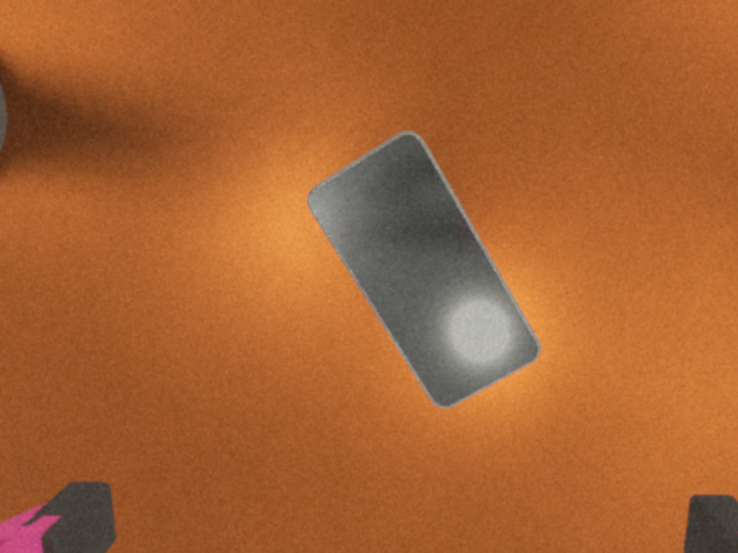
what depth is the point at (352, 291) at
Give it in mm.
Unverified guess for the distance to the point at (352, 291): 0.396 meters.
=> Approx. 294 millimeters
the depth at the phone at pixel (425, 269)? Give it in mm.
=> Approx. 279 millimeters
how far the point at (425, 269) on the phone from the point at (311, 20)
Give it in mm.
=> Approx. 142 millimeters
